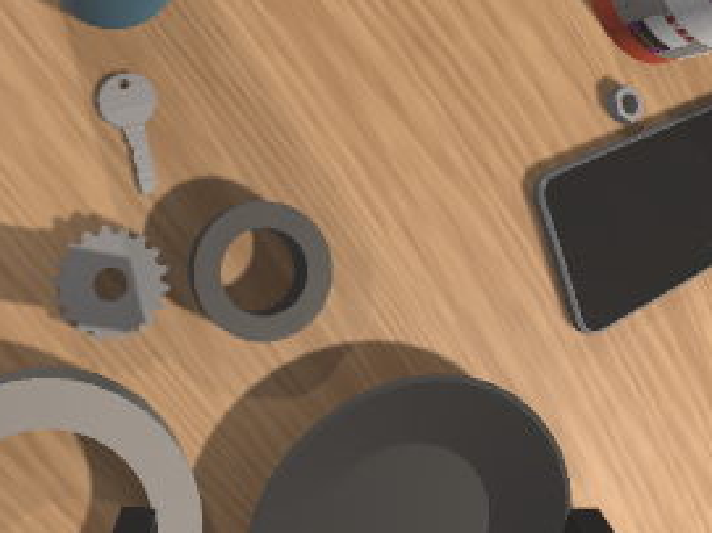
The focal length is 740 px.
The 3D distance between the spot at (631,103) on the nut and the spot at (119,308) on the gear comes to 0.249 metres.
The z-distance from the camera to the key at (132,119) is 0.261 metres.
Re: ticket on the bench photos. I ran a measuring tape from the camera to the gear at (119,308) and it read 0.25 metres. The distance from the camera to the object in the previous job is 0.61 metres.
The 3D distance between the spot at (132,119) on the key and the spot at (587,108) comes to 0.199 metres.
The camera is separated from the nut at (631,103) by 0.331 metres.
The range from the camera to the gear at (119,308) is 0.25 metres.
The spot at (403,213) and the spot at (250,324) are 0.079 metres apart.
